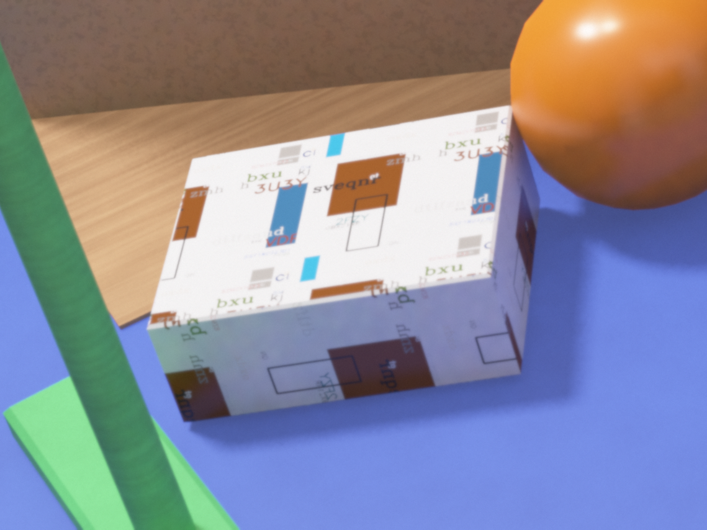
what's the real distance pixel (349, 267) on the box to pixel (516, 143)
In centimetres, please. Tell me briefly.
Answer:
roughly 6.4 cm
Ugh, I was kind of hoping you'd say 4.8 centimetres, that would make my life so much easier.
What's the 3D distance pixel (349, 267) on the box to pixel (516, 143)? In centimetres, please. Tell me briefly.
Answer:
Somewhere around 6.4 cm.
